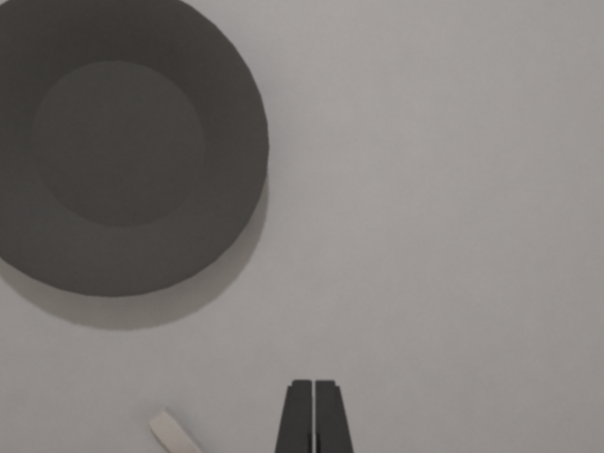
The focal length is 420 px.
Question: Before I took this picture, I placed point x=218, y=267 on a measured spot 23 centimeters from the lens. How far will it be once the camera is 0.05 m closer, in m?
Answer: 0.18

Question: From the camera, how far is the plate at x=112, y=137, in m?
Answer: 0.212

